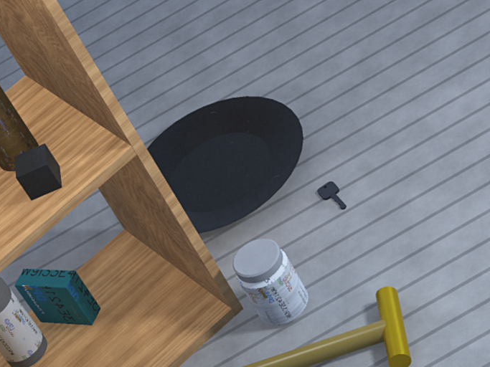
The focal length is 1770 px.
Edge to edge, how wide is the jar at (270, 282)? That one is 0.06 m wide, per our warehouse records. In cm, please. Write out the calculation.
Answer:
True size = 6.0 cm, as given
There's nothing to calculate: the width is 6.0 cm.
